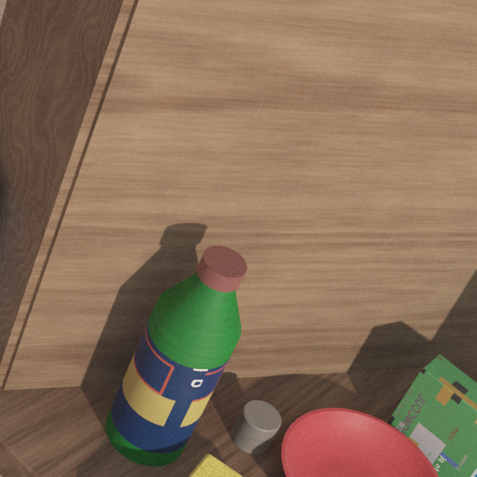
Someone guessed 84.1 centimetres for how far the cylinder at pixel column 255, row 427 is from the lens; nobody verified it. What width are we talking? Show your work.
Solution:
Depth ≈ 92.4 cm
Opposite edges: (238, 417), (273, 436)
Size in the image = √((273 - 238)² + (436 - 417)²) = 40 px
Focal length ≈ 1260 px
Actual size = depth × size in the image / focal length = 92.4 × 40 / 1260 = 2.9 cm
